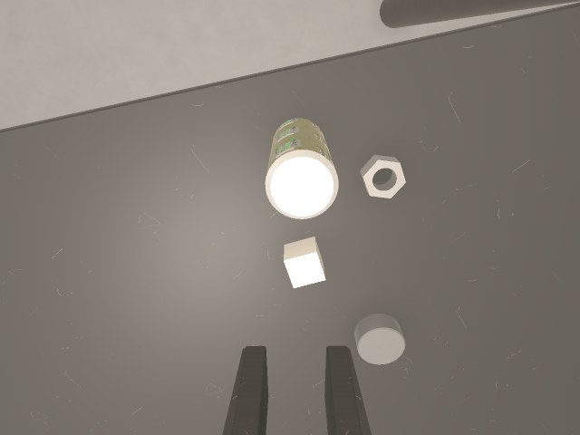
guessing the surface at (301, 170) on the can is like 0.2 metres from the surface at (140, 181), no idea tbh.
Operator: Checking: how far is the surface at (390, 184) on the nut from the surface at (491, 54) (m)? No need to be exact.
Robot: 0.15
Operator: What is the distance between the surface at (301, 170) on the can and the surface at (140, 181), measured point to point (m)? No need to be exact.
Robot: 0.22
